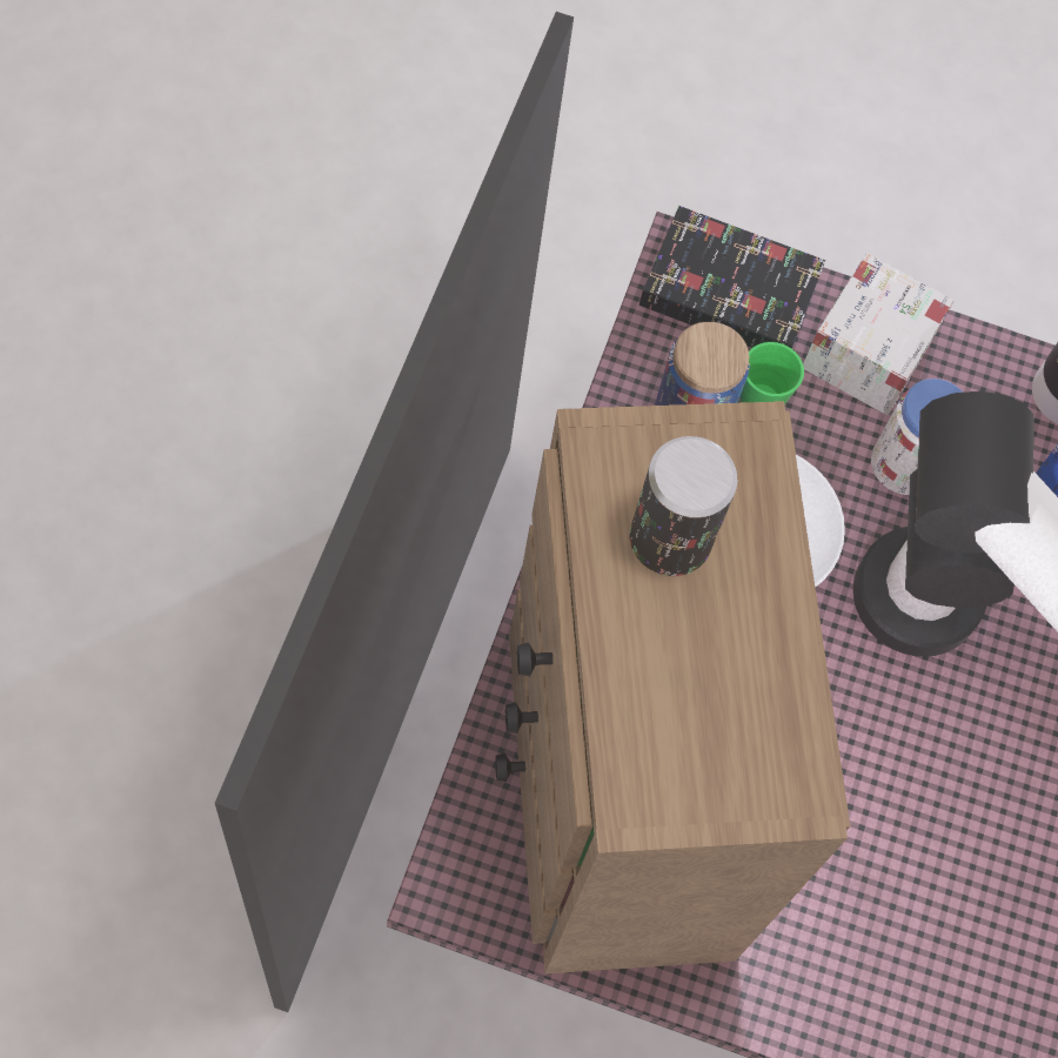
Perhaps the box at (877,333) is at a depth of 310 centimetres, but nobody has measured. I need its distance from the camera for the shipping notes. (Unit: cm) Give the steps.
Real size ≈ 11.1 cm
Edges: (831, 308), (921, 358)
Size in pixels = √((921 − 831)² + (358 − 308)²) = 103 px
Focal length ≈ 1880 px
Depth = focal length × real size / size in pixels = 1880 × 11.1 / 103 = 202.6 cm
